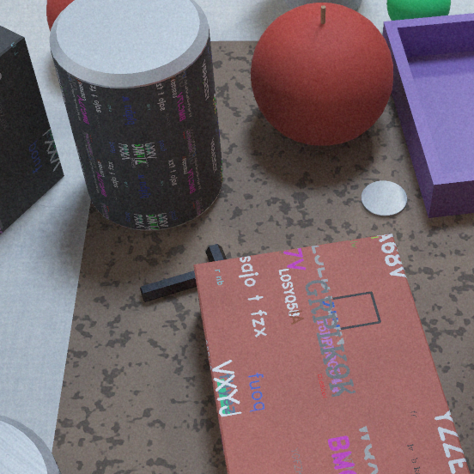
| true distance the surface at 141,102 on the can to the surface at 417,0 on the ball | 21.9cm |
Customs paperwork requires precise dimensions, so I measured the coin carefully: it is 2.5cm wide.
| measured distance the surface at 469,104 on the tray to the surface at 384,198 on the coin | 9.1cm |
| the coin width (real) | 2.5cm |
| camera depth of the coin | 54.1cm |
